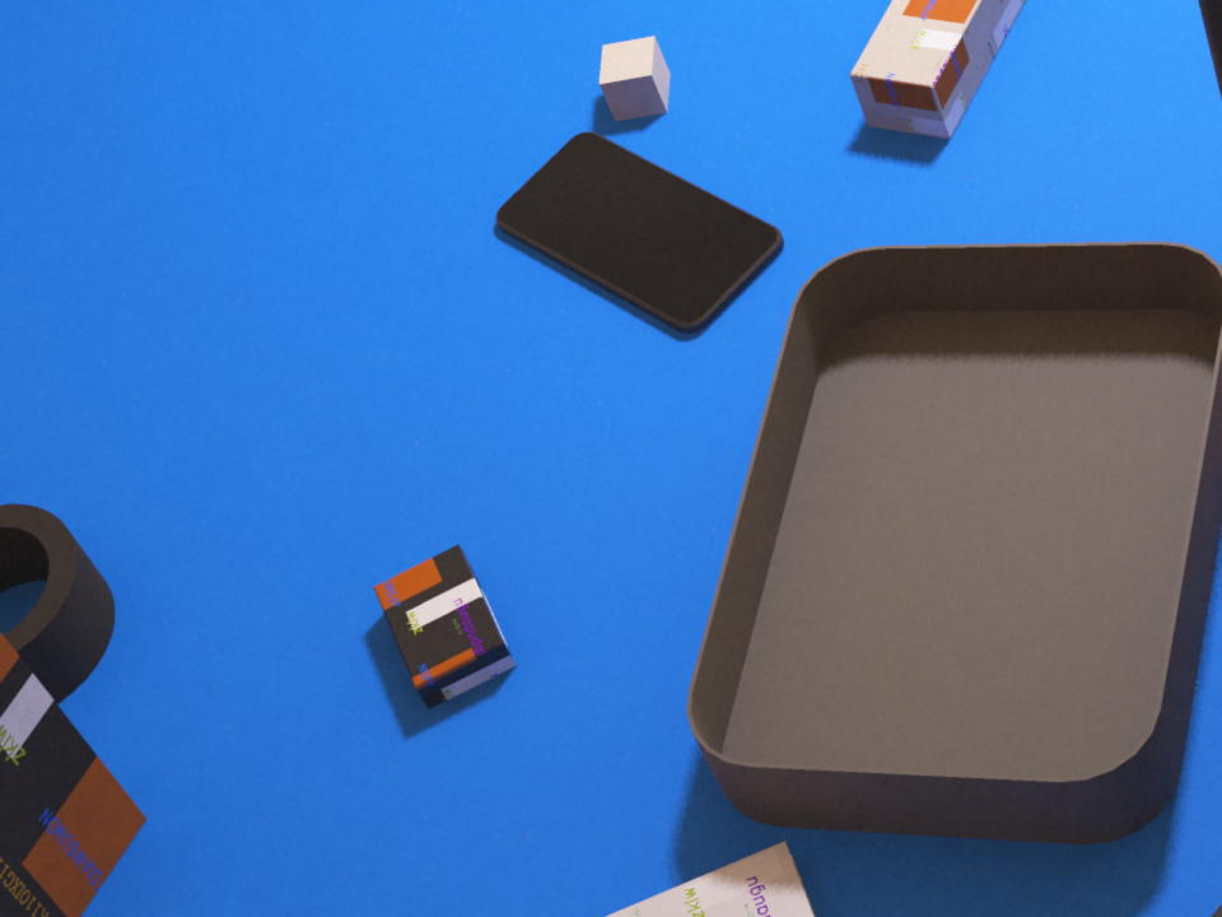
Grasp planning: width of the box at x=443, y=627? The true width of the box at x=443, y=627 is 0.05 m.
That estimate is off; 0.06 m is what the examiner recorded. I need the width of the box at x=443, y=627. The physical width of the box at x=443, y=627 comes out to 0.06 m.
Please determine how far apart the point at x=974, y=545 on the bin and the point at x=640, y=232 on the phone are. As the crow flies, the point at x=974, y=545 on the bin to the point at x=640, y=232 on the phone is 0.37 m.
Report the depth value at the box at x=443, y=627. The depth of the box at x=443, y=627 is 1.96 m.
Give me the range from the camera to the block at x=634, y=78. The camera depth at the block at x=634, y=78 is 2.19 m.
